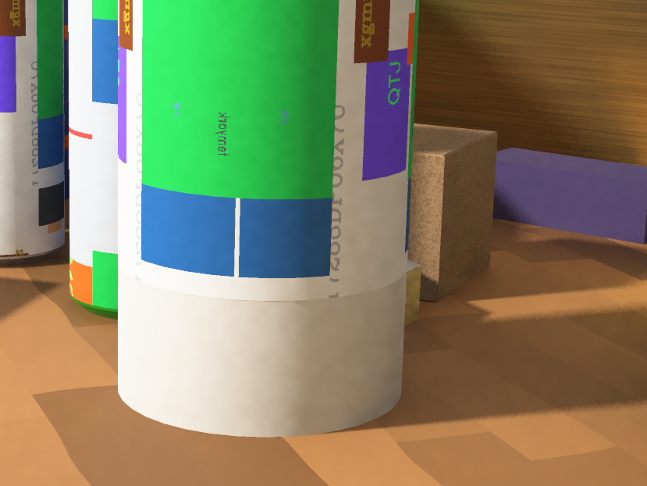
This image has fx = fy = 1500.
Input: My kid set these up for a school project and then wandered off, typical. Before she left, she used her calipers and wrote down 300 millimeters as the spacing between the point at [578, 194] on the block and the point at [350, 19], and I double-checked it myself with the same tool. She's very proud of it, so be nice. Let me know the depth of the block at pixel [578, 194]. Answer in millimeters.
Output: 675 millimeters
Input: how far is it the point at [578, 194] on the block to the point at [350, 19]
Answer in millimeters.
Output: 300 millimeters
